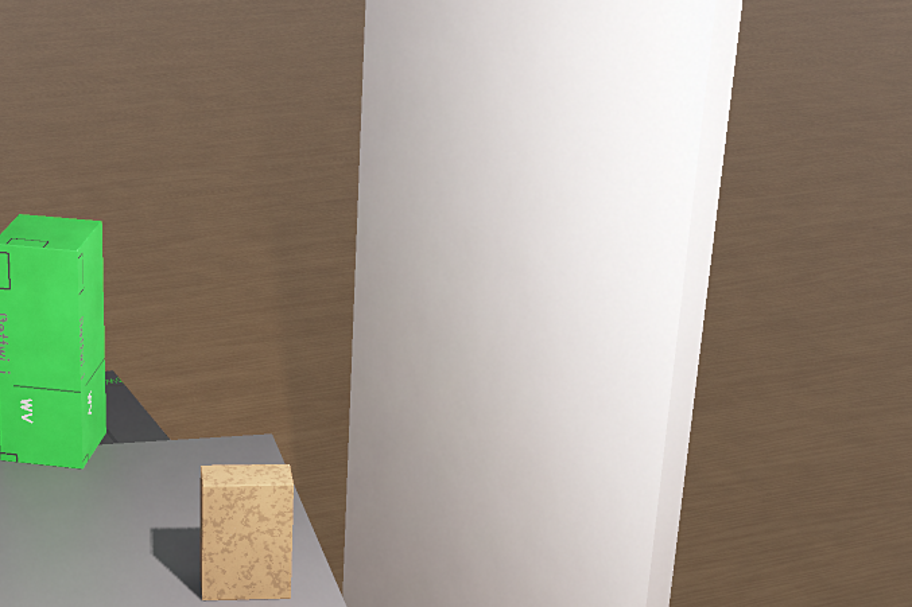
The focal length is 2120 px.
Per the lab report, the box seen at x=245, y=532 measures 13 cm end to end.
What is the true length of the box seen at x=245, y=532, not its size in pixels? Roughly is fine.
Based on your figure, 13 cm.
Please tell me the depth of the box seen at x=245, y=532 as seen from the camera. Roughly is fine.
Depth: 197 cm.
